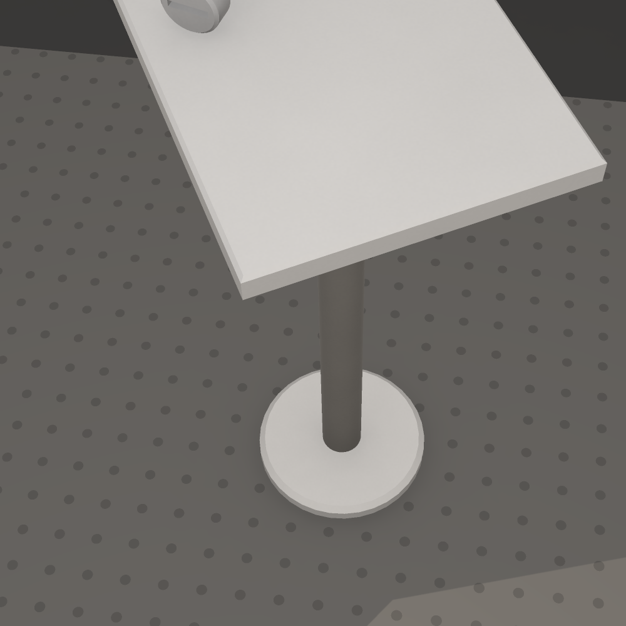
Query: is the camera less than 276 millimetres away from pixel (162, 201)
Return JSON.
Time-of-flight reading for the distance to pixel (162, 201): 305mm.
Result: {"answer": false}
